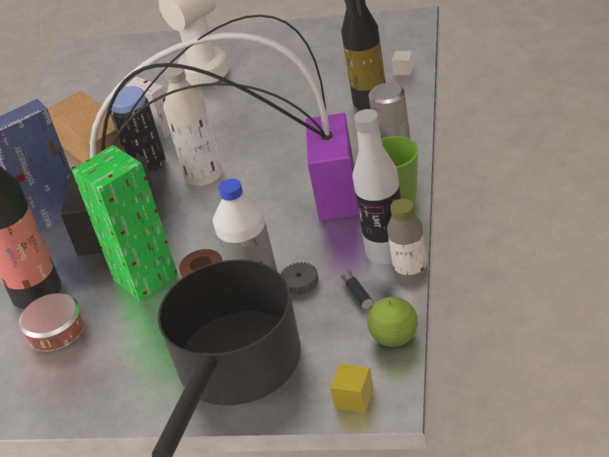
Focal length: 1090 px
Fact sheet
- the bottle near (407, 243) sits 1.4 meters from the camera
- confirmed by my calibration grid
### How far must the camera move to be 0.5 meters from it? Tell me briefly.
Going by the figure you gave, it's 0.9 meters.

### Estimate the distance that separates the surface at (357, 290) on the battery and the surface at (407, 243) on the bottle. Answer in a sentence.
The Euclidean distance from the surface at (357, 290) on the battery to the surface at (407, 243) on the bottle measures 0.09 meters.

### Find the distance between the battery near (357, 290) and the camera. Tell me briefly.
The depth at the battery near (357, 290) is 1.43 meters.

